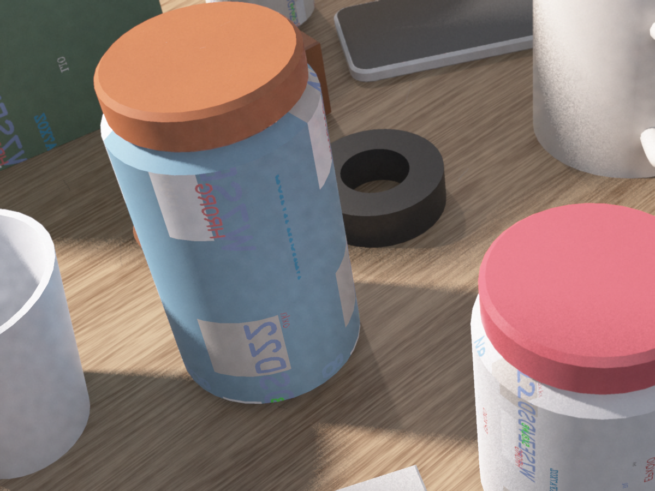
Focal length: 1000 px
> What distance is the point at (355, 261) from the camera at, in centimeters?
44.4 centimetres
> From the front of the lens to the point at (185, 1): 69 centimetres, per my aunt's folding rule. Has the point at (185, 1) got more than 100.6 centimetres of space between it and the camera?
no
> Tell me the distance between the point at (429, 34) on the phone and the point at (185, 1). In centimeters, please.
18.8 centimetres
